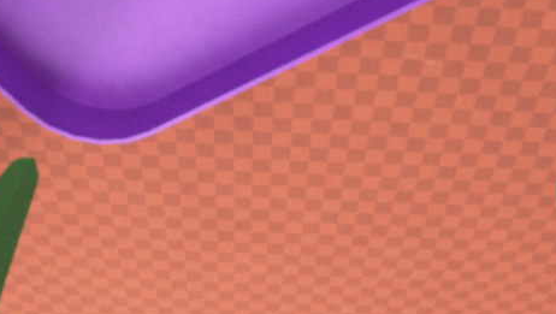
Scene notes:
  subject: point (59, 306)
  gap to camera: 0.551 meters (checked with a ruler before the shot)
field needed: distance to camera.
0.551 meters
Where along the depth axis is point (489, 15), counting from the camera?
About 0.365 meters
